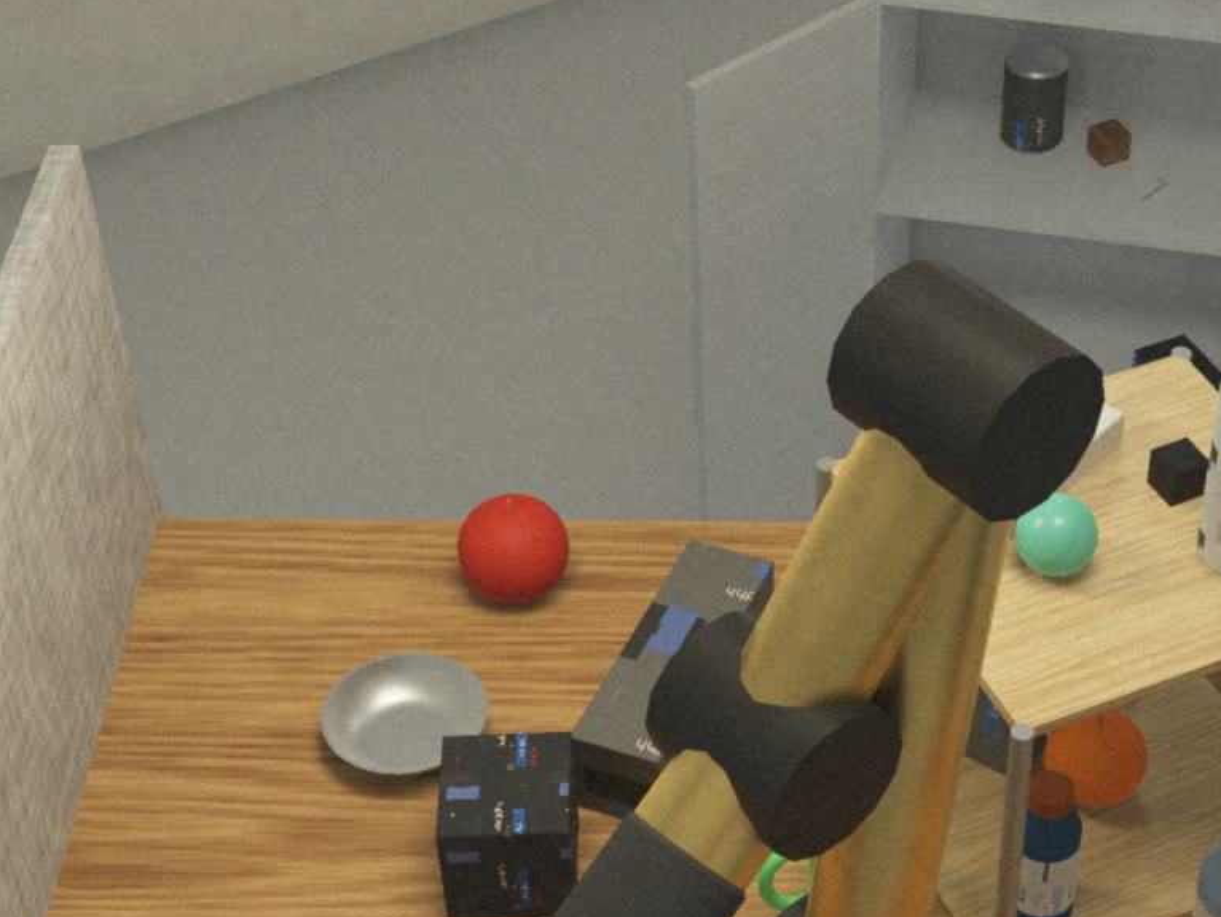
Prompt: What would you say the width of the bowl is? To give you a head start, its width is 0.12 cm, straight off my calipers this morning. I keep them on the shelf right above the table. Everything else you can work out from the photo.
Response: About 0.12 metres, going by the photo. Is 0.12 cm a typo?

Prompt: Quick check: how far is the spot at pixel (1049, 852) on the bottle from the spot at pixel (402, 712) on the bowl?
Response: approximately 0.49 metres

